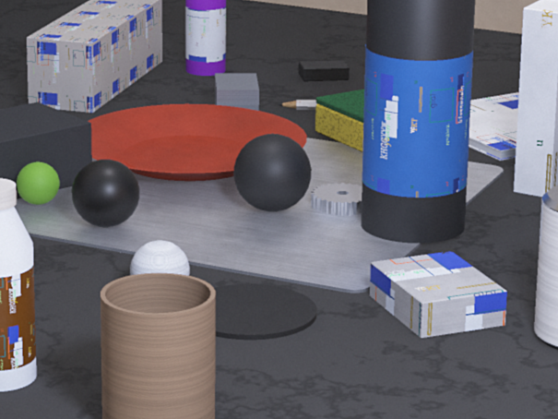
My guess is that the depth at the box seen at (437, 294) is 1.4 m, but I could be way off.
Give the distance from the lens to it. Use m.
1.46 m
